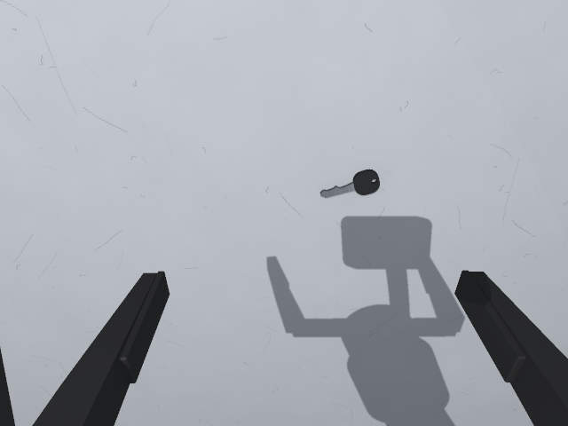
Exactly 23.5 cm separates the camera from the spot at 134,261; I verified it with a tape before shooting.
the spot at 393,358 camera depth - 28.9 cm.
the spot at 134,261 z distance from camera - 23.5 cm.
